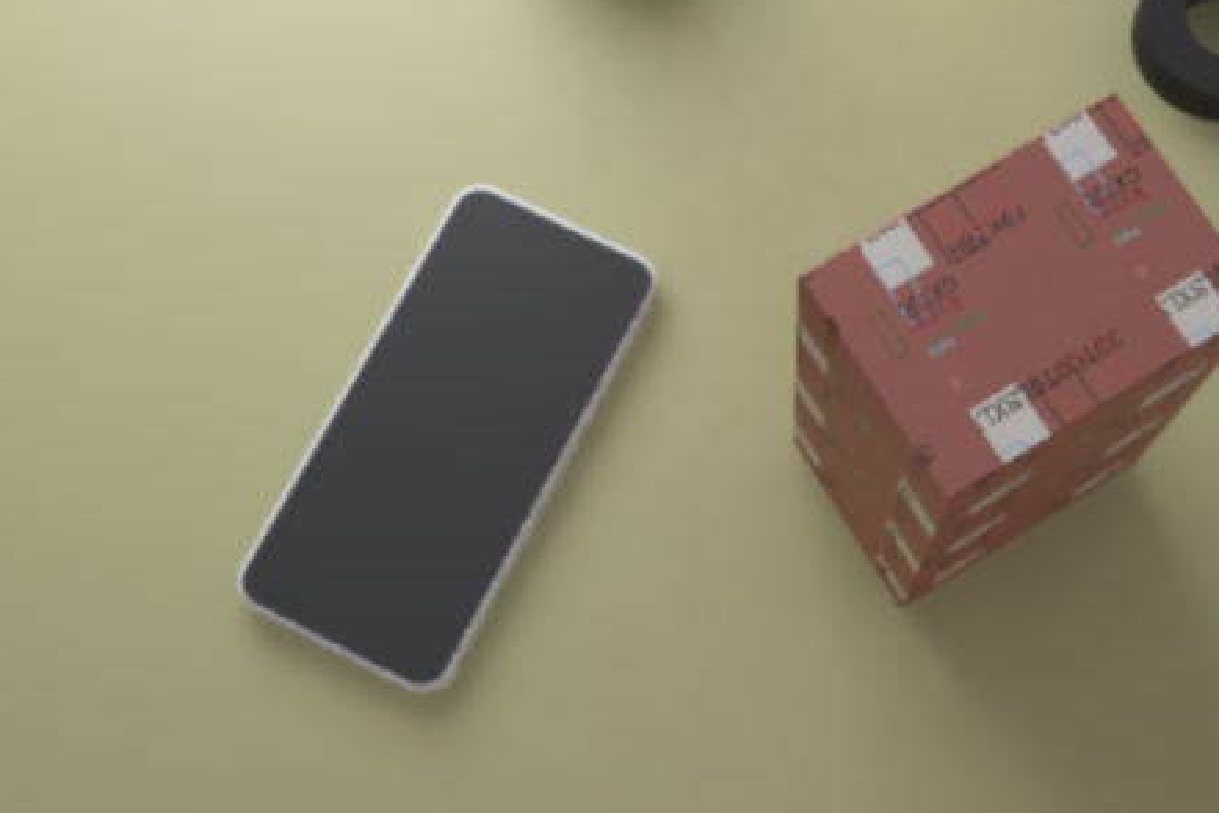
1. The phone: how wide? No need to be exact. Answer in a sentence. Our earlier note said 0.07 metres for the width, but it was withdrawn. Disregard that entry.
I'd put it at 0.08 metres.
